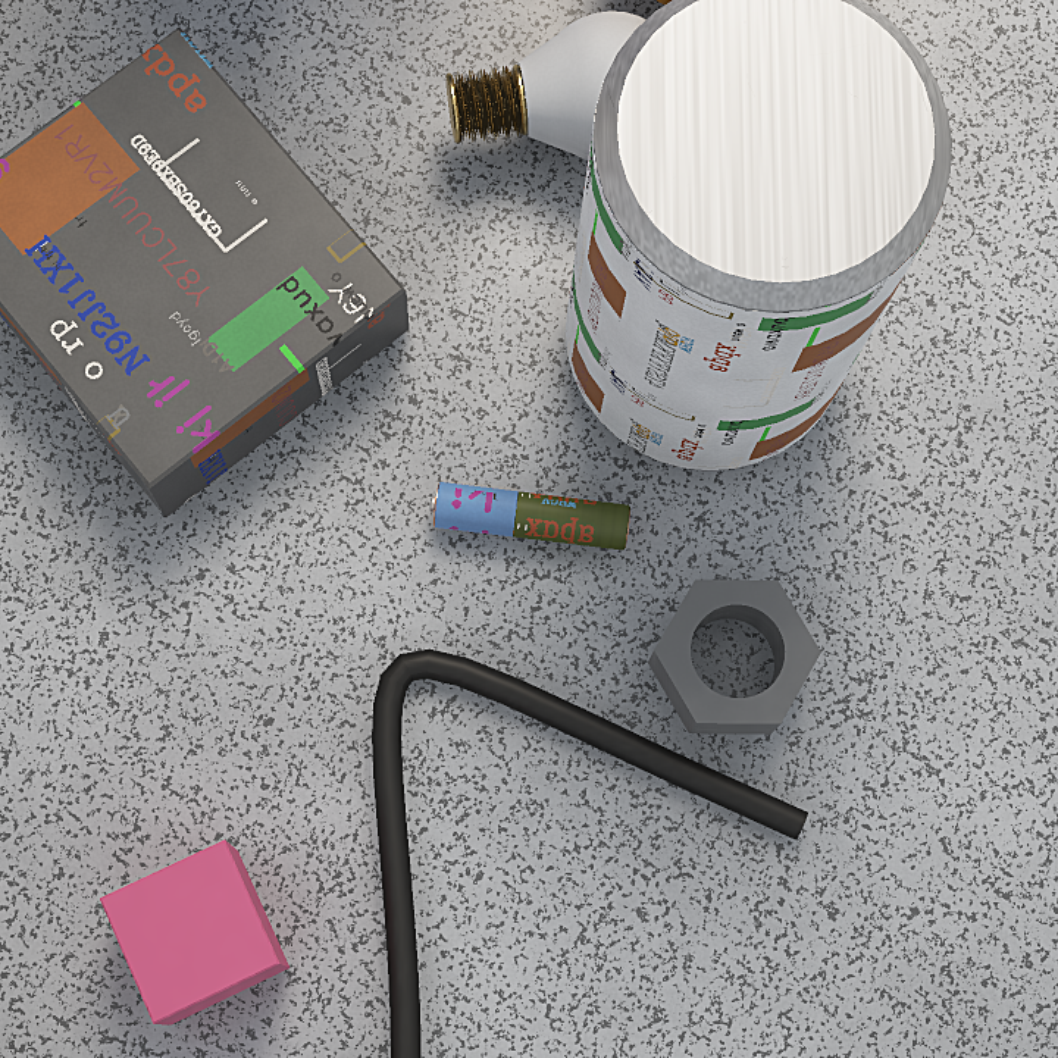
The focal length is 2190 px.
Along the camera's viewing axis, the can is 0.39 meters out.
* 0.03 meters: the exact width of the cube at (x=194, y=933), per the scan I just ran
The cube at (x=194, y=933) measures 0.03 meters across.
